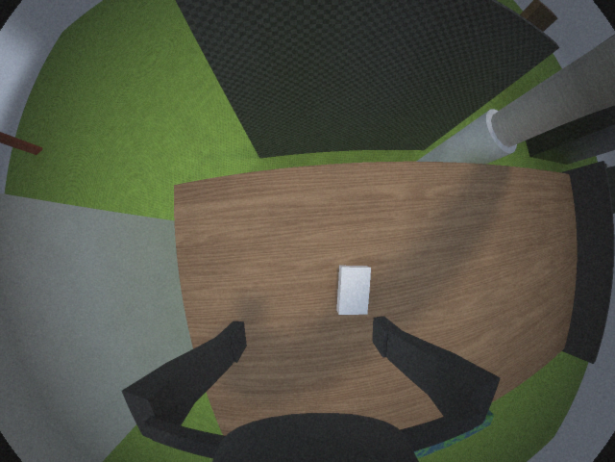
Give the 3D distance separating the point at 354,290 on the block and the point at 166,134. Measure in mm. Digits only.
1442
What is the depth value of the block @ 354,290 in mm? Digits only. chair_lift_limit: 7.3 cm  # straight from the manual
266
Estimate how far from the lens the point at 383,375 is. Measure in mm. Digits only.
282
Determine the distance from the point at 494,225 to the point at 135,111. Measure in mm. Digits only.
1959
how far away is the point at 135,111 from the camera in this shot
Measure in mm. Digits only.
1145
